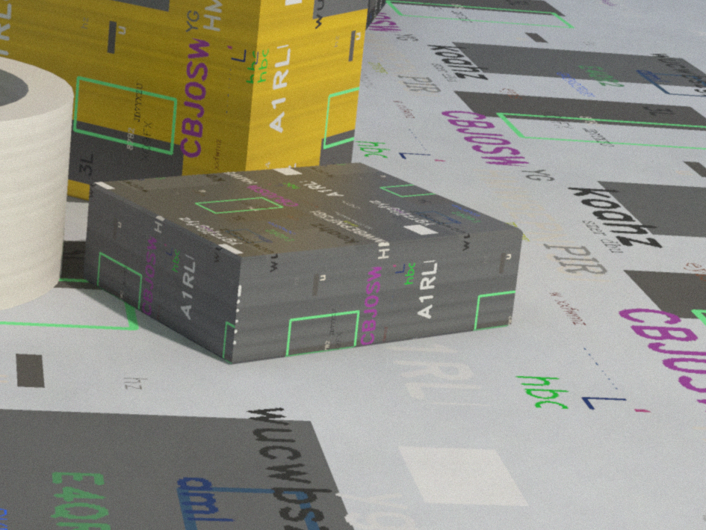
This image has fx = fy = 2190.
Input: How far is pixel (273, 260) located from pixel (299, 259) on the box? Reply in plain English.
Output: Looks like 8 mm.
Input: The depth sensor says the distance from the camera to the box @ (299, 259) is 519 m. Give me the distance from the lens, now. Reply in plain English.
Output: It looks closer to 519 mm, so I'd double-check that 519 m.
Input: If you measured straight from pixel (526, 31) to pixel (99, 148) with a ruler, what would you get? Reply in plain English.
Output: It's about 406 mm.
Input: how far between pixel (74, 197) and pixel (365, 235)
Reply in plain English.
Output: Somewhere around 138 mm.
